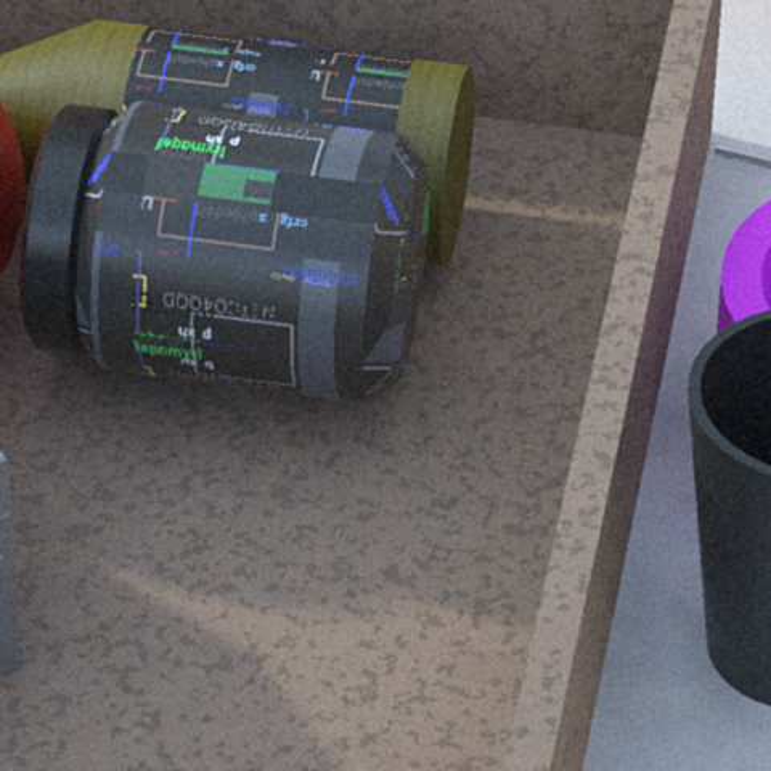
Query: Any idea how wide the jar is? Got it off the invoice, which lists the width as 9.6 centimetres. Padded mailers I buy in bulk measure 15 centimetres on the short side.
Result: 9.6 centimetres
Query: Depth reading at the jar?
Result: 143.9 centimetres
